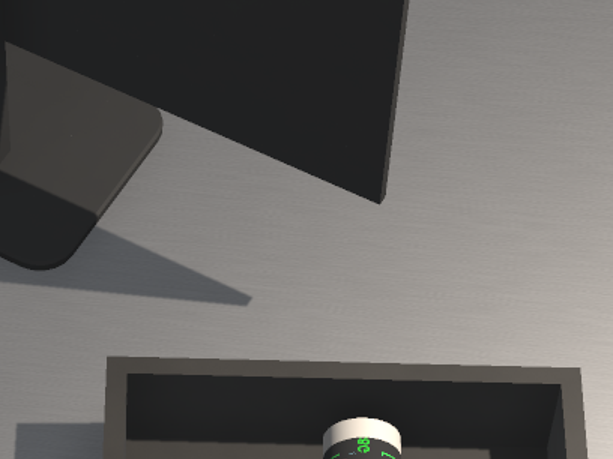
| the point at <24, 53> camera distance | 202 centimeters |
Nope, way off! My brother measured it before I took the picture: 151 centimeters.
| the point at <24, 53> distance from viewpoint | 151 centimeters |
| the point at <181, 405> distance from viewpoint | 134 centimeters |
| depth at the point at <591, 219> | 147 centimeters |
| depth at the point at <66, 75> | 150 centimeters |
